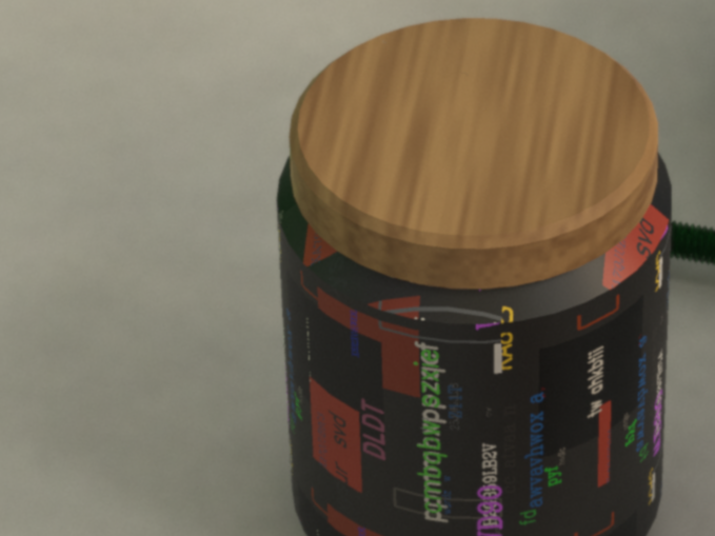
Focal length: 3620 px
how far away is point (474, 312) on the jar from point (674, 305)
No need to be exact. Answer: Looks like 6 inches.
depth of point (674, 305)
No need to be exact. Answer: About 36 inches.
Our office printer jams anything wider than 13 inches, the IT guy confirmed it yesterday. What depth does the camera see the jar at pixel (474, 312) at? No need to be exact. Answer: 30 inches.
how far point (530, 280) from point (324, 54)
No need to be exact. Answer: Just about 10 inches.
